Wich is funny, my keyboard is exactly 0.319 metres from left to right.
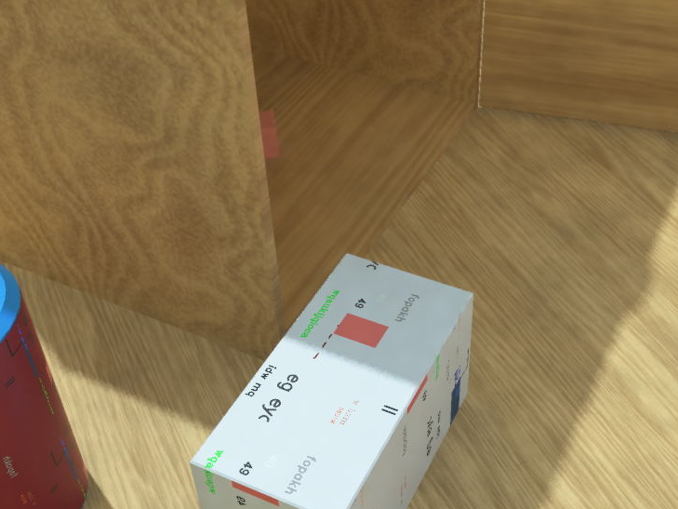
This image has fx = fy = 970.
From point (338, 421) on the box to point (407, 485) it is 0.06 metres.
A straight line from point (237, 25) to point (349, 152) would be 0.254 metres long.
